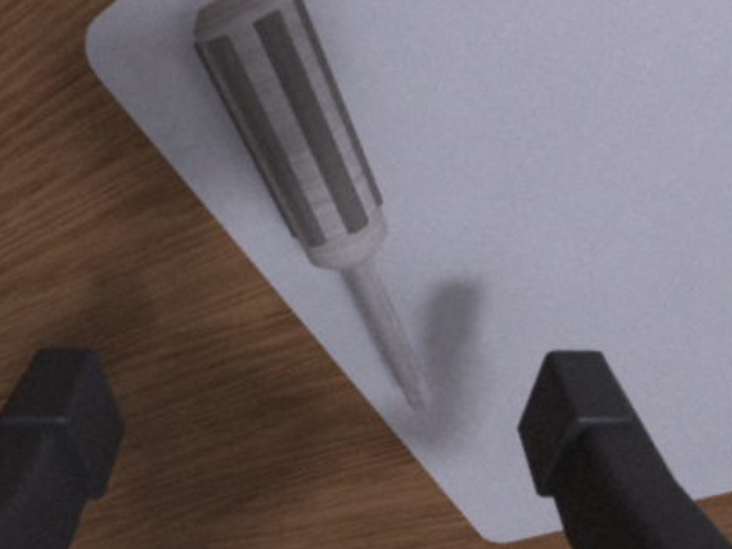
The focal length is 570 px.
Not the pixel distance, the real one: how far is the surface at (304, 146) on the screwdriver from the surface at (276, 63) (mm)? Roughly 17 millimeters.
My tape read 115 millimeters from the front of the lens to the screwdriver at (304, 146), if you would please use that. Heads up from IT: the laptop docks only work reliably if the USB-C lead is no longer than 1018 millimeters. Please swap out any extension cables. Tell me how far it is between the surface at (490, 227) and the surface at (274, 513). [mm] Roughly 155 millimeters.
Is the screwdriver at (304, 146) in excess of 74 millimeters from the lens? Yes.
